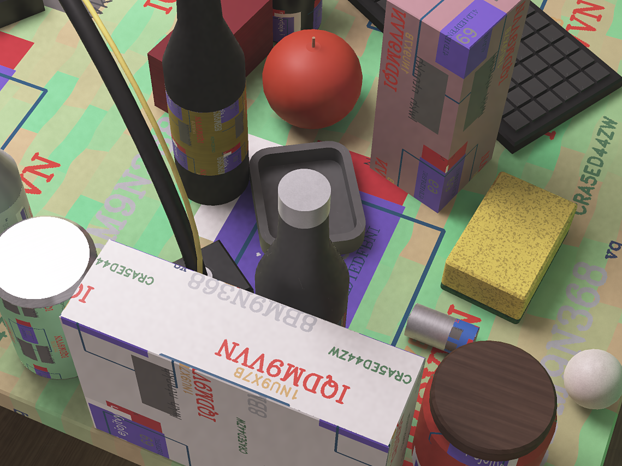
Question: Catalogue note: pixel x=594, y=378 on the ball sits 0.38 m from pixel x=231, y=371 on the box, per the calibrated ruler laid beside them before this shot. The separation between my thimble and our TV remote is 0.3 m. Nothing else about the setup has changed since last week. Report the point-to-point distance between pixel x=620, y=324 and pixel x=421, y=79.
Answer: 0.331 m

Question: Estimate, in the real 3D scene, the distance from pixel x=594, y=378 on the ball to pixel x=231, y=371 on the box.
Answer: 0.38 m

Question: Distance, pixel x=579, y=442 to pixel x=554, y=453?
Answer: 0.028 m

